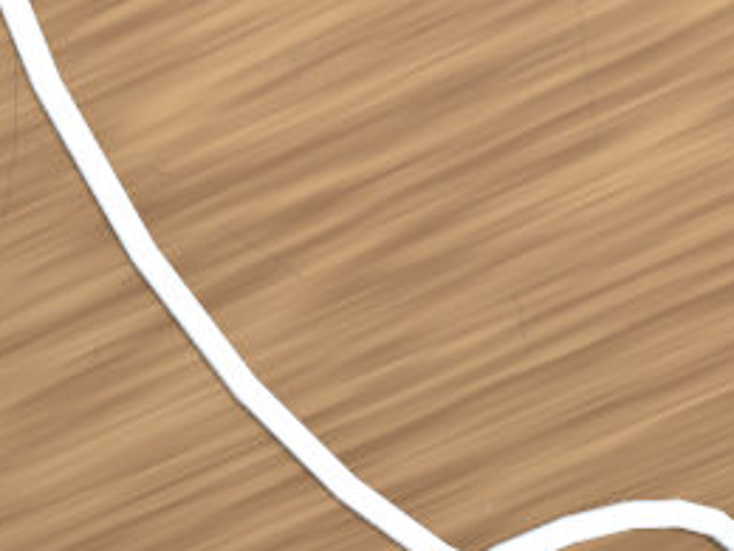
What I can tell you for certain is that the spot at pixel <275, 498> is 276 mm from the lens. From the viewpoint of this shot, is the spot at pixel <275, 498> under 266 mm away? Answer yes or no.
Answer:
no
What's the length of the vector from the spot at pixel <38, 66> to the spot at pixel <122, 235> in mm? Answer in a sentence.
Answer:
I get 45 mm.
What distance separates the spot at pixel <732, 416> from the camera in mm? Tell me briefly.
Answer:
268 mm from the camera.
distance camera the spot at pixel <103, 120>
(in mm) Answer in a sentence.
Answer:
The depth is 256 mm.
